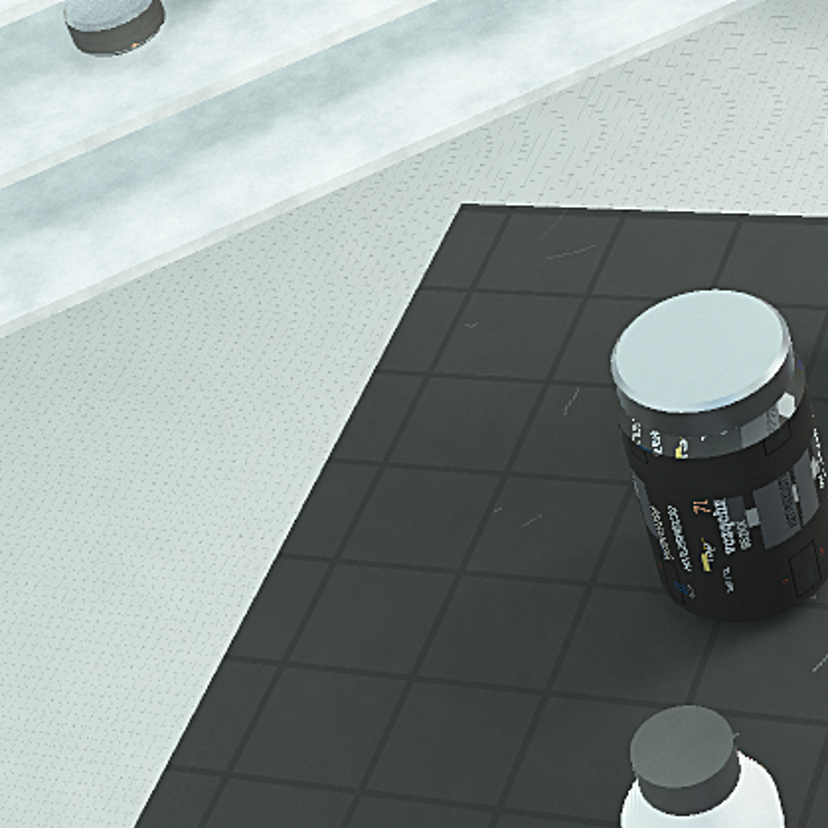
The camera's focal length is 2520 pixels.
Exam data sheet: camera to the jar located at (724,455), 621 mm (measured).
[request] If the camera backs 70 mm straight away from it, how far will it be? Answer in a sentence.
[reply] That comes to 691 mm.
